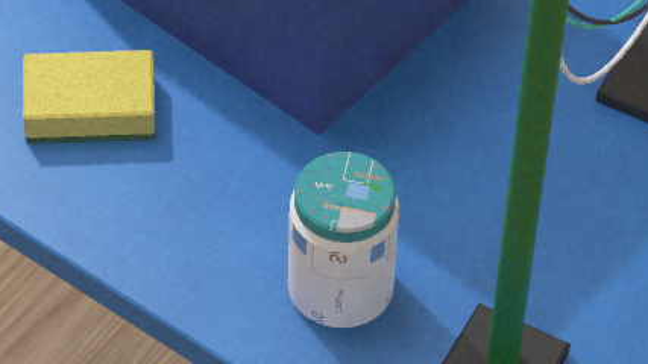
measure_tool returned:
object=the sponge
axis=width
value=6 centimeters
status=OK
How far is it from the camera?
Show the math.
True span: about 6.0 cm (given)
Edge pixels: (87, 52), (89, 141)
Span in pixels = sqrt((89 - 87)^2 + (141 - 52)^2) = 89 px
Focal length: about 2700 px
Depth = focal length * true span / span in pixels = 2700 * 6.0 / 89 = 182.0 cm
